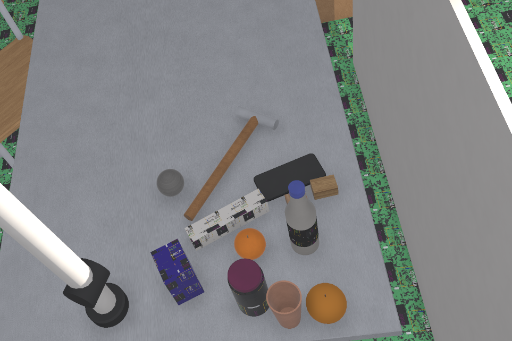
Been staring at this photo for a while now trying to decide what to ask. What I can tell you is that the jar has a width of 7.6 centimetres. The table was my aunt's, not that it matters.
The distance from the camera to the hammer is 165.5 centimetres.
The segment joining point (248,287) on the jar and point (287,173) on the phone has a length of 42.3 centimetres.
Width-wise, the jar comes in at 7.6 centimetres.
